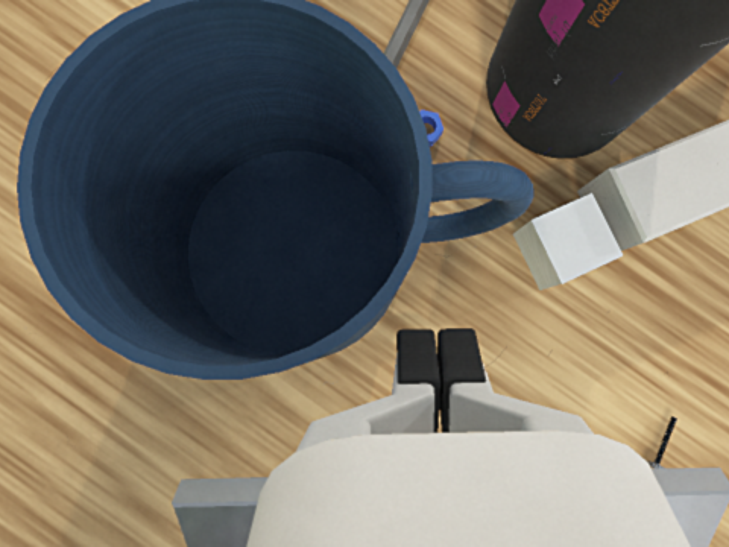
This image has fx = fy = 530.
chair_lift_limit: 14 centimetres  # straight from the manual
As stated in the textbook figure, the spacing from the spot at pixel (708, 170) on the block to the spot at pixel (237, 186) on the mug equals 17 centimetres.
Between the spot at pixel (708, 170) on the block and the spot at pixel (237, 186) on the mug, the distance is 17 centimetres.
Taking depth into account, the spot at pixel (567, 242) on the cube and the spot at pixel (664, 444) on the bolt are 9 centimetres apart.
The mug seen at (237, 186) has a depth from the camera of 21 centimetres.
